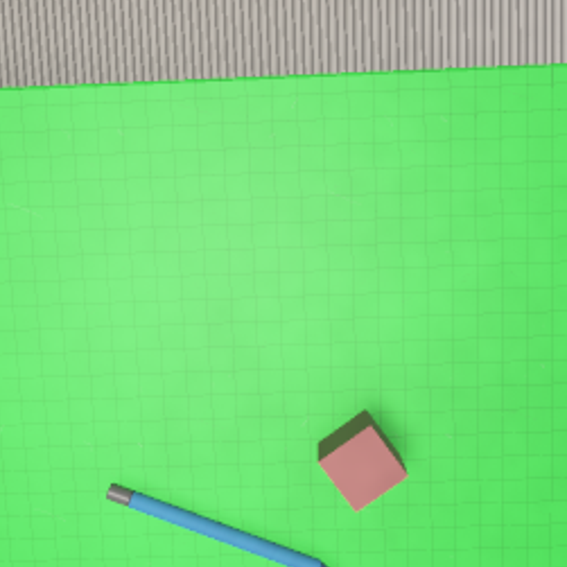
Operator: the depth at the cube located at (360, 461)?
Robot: 0.386 meters.
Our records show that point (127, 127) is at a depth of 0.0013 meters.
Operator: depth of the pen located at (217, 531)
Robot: 0.417 meters.
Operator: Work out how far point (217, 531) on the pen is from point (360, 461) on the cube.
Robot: 0.094 meters.
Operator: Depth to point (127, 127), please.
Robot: About 0.408 meters, going by the photo. Is 0.0013 meters a typo?
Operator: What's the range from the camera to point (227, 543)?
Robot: 0.419 meters.
